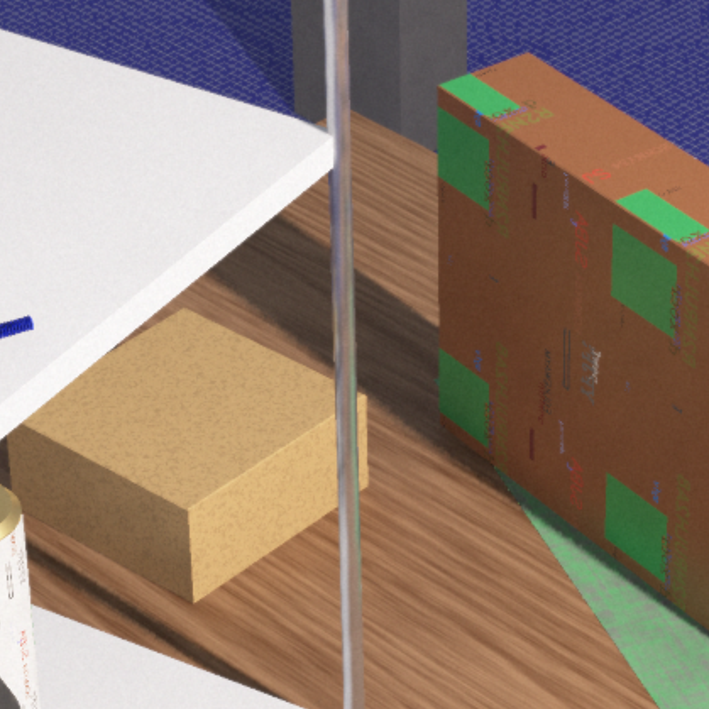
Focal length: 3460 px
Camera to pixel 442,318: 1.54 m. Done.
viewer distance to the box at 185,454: 1.47 m
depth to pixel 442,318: 1.54 m
